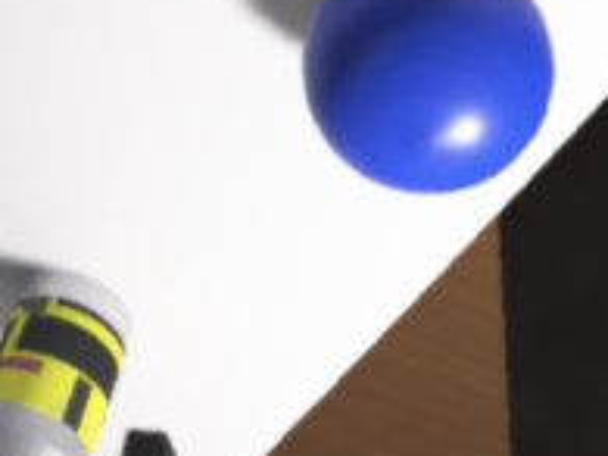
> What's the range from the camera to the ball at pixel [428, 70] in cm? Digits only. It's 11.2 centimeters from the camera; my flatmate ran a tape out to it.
11.2
